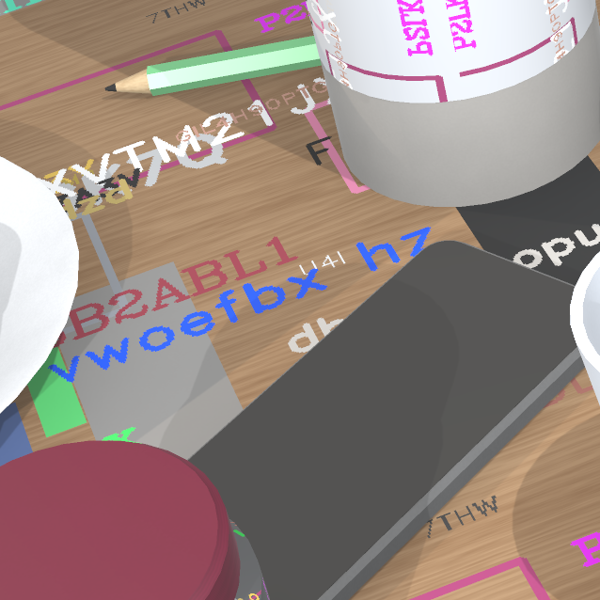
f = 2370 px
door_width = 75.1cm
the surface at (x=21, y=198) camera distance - 74.9cm
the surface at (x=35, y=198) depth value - 74.5cm
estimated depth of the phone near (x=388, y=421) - 65.2cm
